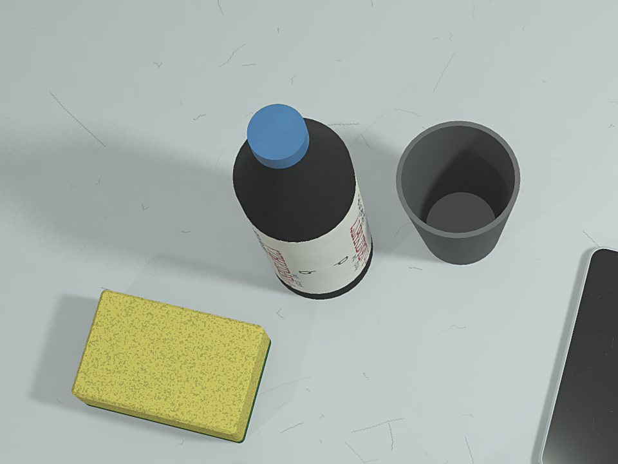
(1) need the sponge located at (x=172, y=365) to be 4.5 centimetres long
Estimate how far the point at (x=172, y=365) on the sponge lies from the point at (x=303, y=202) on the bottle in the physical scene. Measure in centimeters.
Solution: approximately 16.8 centimetres
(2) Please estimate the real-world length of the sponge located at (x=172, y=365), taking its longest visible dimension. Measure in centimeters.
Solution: approximately 10.8 centimetres
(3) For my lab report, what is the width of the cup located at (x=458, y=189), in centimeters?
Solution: approximately 7 centimetres
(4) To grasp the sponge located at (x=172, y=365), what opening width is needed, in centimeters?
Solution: approximately 7 centimetres
